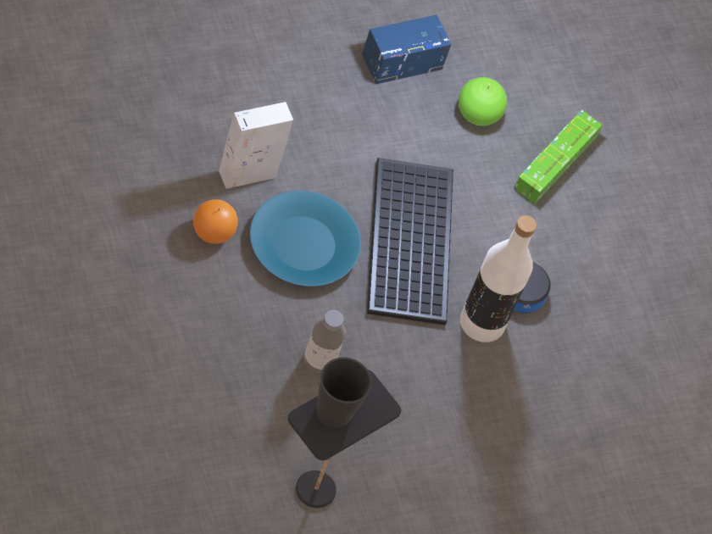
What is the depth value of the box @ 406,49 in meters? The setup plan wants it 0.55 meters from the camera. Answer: around 4.42m
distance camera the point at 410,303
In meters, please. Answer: around 4.23m
